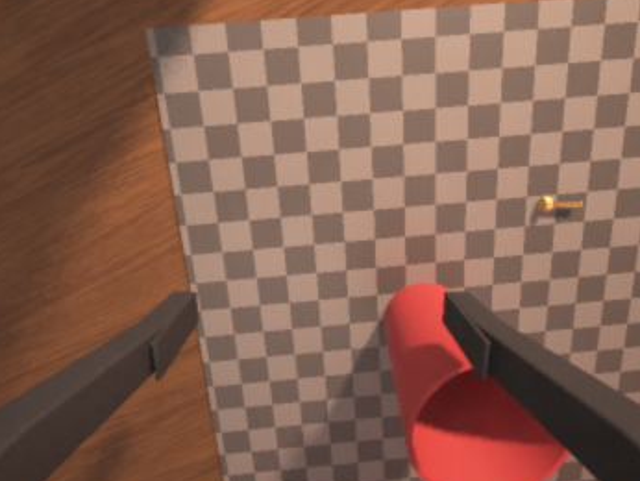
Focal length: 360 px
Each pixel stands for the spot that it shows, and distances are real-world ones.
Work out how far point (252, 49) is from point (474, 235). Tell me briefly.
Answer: My estimate is 187 millimetres.
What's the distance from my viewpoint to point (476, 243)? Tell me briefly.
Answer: Approximately 246 millimetres.
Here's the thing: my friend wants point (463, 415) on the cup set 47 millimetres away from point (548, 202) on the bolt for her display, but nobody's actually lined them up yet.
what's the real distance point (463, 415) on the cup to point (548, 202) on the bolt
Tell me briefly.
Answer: roughly 142 millimetres
